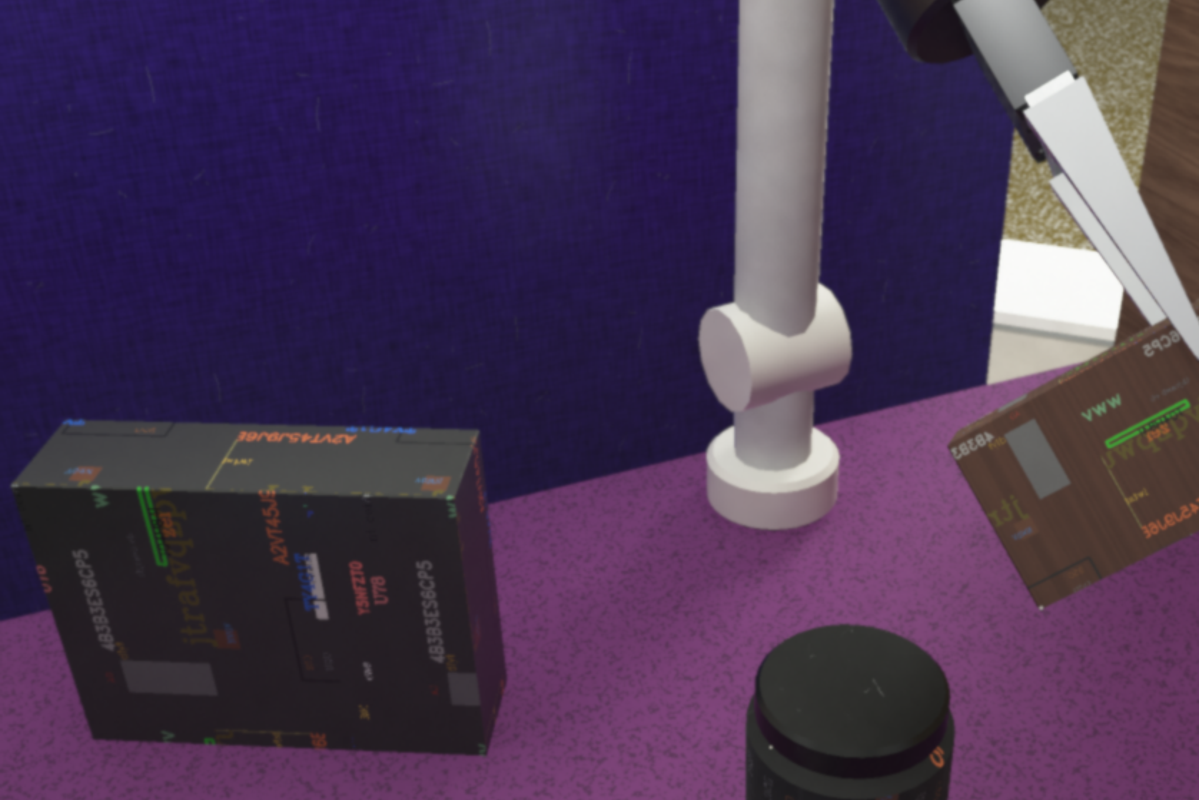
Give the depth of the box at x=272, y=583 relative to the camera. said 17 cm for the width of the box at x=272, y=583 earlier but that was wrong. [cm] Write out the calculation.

Actual size ≈ 21.4 cm
Edges: (42, 581), (497, 593)
Size in the image = √((497 - 42)² + (593 - 581)²) = 455 px
Focal length ≈ 1450 px
Distance = focal length × actual size / size in the image = 1450 × 21.4 / 455 = 68.2 cm
